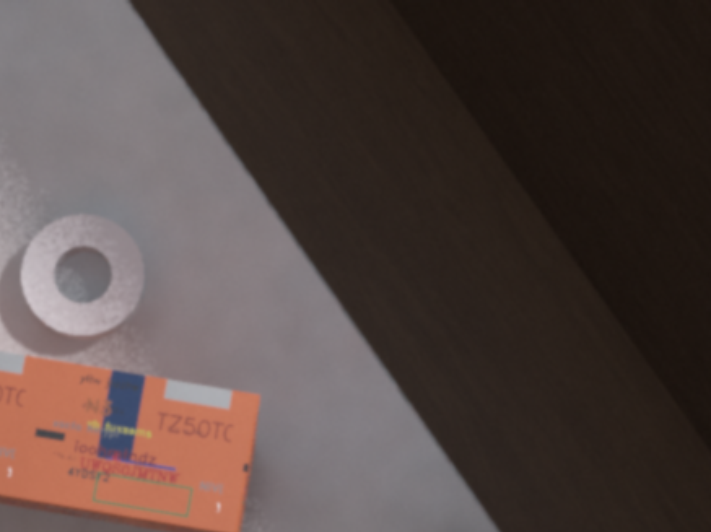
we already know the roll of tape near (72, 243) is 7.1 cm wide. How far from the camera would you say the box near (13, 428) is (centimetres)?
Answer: Around 69.1 cm
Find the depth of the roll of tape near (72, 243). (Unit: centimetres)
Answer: Around 98.6 cm
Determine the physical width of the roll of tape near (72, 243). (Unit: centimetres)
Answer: 7.1 cm
